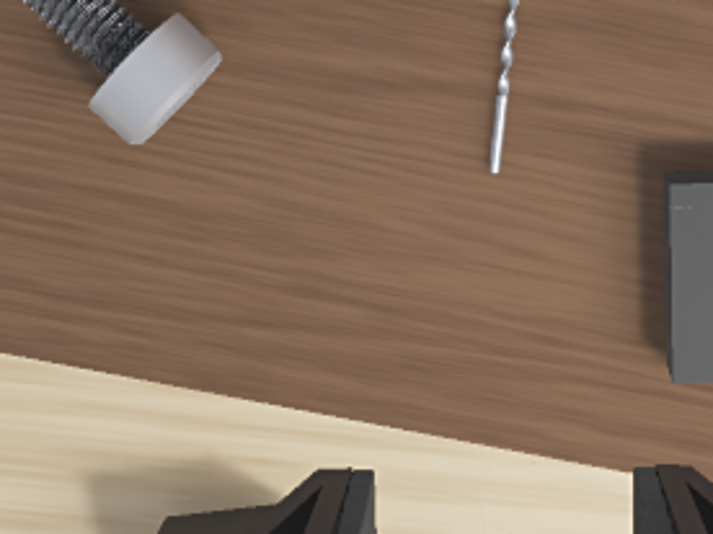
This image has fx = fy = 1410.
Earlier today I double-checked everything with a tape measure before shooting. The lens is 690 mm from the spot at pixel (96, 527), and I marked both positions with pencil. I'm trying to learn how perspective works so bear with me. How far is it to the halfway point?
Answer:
345 mm
